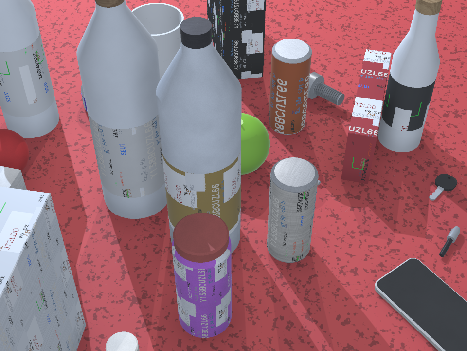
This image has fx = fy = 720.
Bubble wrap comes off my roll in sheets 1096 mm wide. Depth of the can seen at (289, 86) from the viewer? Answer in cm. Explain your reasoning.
True size ≈ 13.8 cm
Edge pixels: (288, 134), (292, 38)
Size in the image = sqrt((292 - 288)^2 + (134 - 38)^2) = 96 px
Depth = focal length * true size / size in the image = 720 * 13.8 / 96 = 103.5 cm
